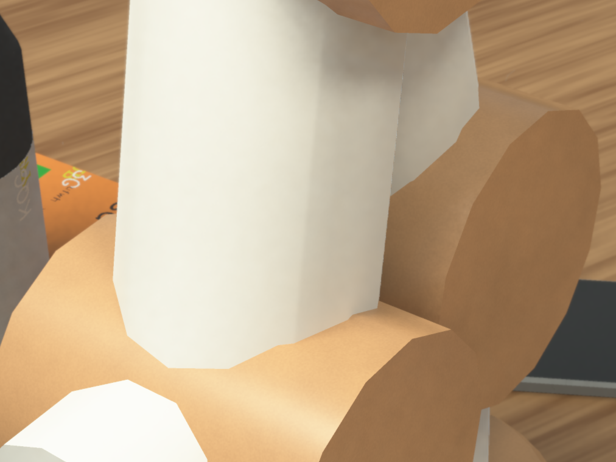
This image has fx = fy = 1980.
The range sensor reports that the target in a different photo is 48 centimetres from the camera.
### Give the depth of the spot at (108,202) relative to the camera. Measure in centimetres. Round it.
87 centimetres

